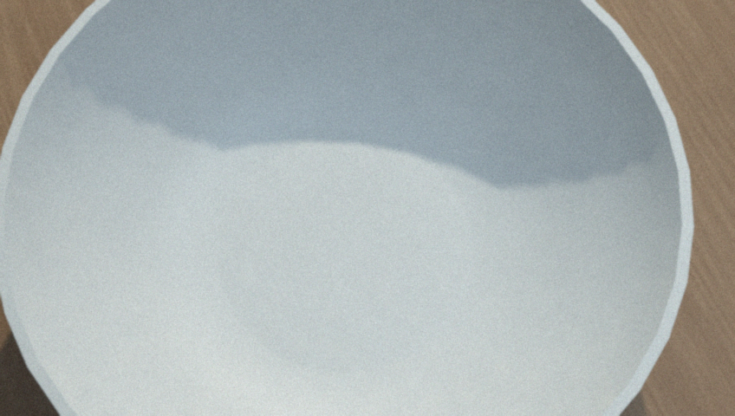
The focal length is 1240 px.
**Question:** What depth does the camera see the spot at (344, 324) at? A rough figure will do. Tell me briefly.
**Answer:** Close to 0.35m.

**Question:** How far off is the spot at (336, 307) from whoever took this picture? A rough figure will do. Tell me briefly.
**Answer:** Maybe 0.36m.

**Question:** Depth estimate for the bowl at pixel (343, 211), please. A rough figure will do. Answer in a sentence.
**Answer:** That's 0.37m.

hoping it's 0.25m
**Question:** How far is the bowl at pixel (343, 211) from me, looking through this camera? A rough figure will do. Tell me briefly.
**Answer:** Maybe 0.37m.

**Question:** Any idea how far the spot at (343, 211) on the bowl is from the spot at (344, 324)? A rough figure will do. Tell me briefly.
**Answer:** Around 0.04m.

